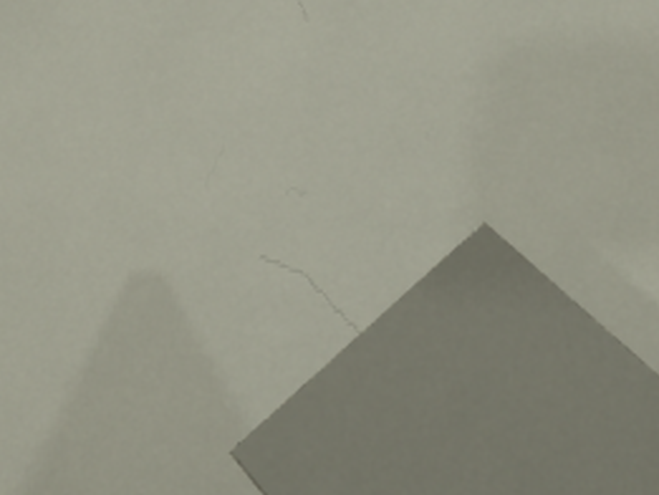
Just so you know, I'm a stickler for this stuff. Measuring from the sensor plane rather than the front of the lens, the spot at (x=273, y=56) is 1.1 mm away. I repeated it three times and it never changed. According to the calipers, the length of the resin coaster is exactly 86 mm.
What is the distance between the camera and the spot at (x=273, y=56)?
About 165 mm, going by the photo. Is 1.1 mm a typo?
